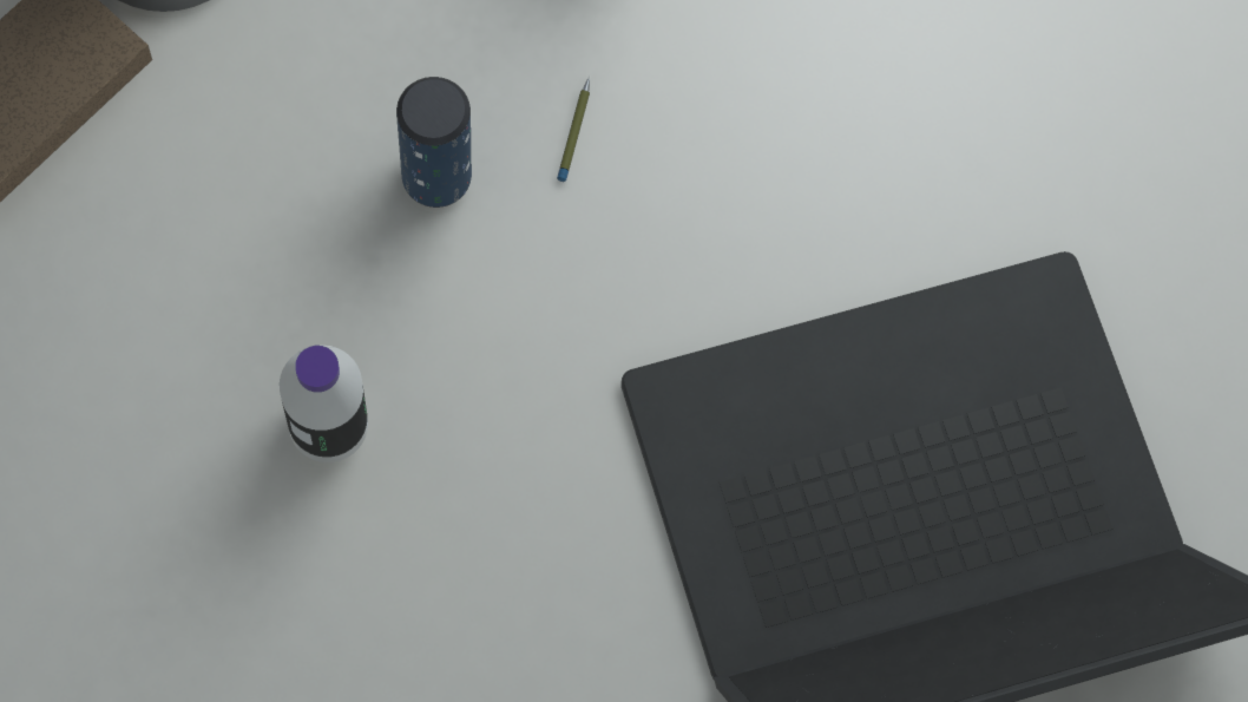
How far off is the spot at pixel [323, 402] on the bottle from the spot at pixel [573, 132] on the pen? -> about 0.32m
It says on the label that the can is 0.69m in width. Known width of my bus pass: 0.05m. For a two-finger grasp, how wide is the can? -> It looks closer to 0.05m, so I'd double-check that 0.69m.
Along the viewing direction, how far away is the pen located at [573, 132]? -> about 2.1m
